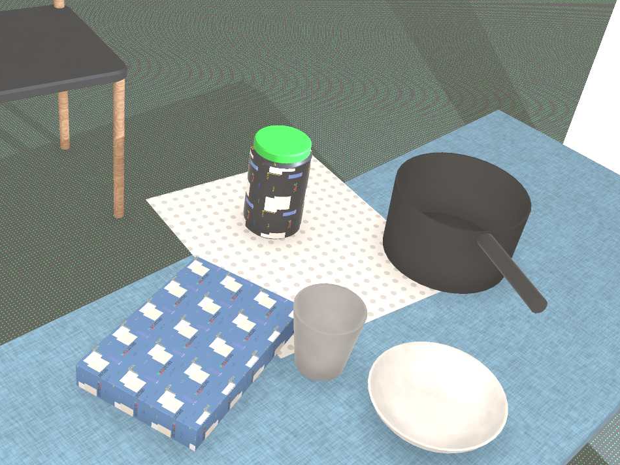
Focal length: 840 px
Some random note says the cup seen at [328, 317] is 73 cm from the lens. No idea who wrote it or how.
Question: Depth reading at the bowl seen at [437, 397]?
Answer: 105 cm.

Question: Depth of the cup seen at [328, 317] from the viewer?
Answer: 107.4 cm.

